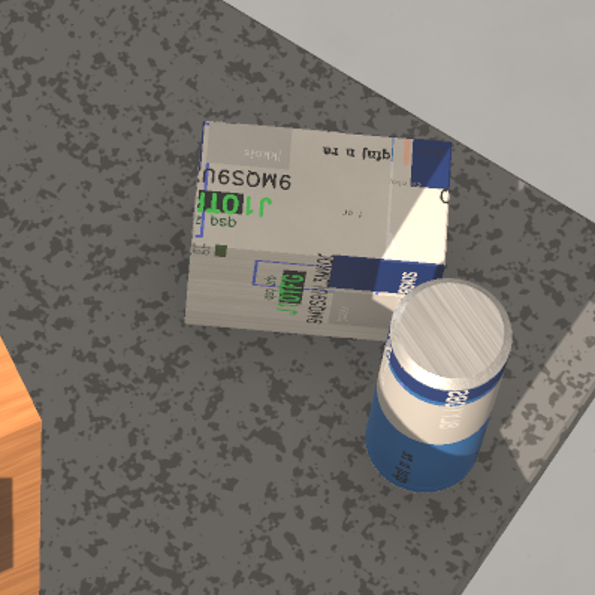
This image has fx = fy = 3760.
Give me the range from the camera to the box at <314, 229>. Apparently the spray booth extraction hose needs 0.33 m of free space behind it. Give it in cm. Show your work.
True span ≈ 11.4 cm
Edges: (193, 222), (446, 243)
Span in pixels = sqrt((446 - 193)^2 + (243 - 222)^2) = 254 px
Distance from the camera = focal length * true span / span in pixels = 3760 * 11.4 / 254 = 168.8 cm
